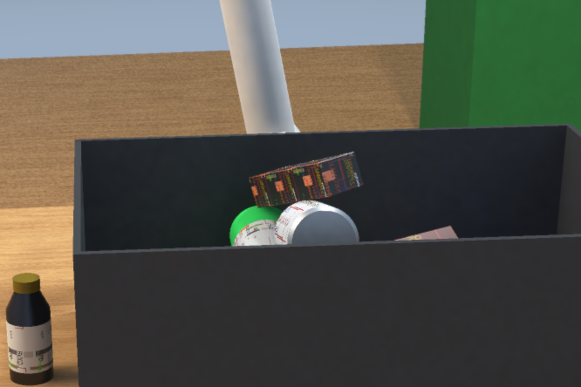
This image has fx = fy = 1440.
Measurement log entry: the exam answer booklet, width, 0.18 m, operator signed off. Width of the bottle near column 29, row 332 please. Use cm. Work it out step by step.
Depth ≈ 158.0 cm
Endpoints: (7, 330), (51, 327)
Apparent span = √((51 - 7)² + (330 - 327)²) = 44 px
Physical span = depth · apparent span / focal length = 158.0 · 44 / 1440 = 4.8 cm
